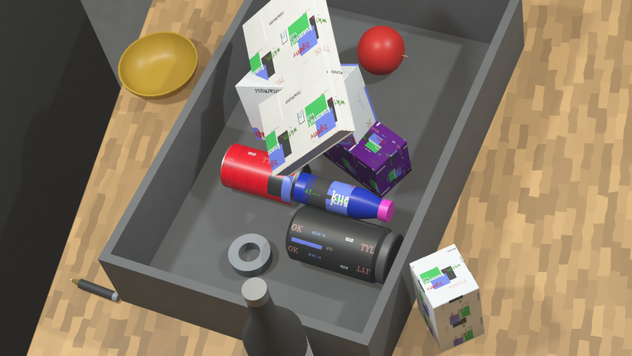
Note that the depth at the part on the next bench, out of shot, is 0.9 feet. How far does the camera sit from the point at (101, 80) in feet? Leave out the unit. 8.6
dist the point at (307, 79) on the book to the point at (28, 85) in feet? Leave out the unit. 2.3
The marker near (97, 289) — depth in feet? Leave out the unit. 6.3
